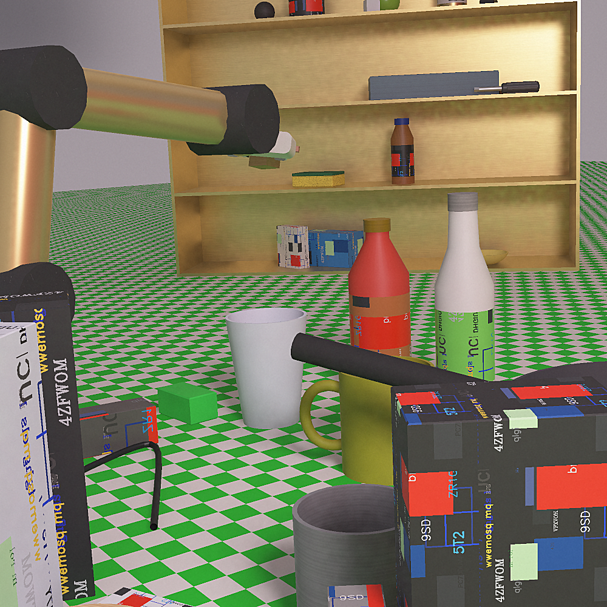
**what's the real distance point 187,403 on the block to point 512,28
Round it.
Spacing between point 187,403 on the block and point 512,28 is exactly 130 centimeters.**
130 centimeters.

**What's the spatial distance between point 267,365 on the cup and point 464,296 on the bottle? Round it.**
21 centimeters.

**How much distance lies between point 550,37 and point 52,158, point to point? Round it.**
129 centimeters.

